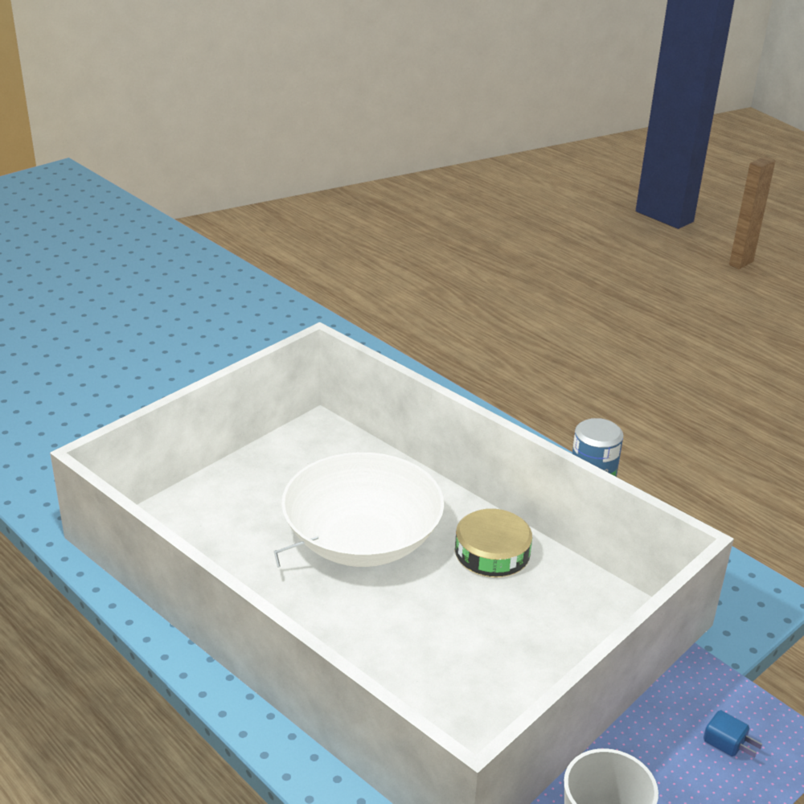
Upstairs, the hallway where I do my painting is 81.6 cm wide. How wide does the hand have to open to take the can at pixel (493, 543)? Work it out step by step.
Distance from the camera ≈ 129.5 cm
Opposite edges: (455, 542), (531, 542)
Span in the image = 531 - 455 = 76 px
Focal length ≈ 1180 px
Actual span = distance from the camera × span in the image / focal length = 129.5 × 76 / 1180 = 8.3 cm
